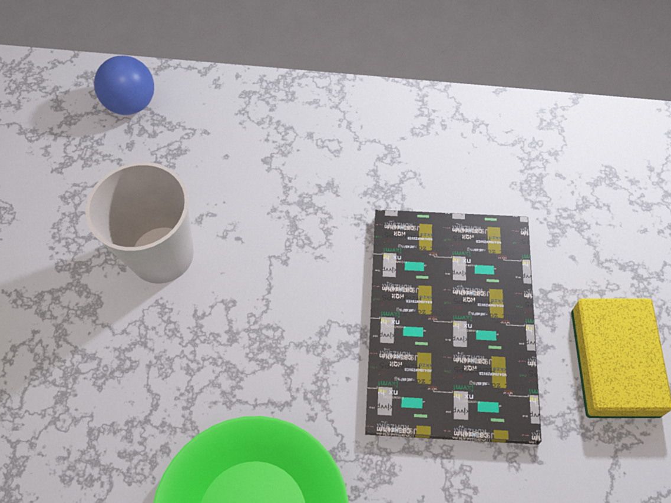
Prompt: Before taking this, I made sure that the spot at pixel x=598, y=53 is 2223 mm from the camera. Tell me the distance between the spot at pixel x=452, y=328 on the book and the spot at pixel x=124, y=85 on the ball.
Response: Straight line: 465 mm.

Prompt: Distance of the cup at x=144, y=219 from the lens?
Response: 833 mm.

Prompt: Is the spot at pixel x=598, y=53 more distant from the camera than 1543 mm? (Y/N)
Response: Y

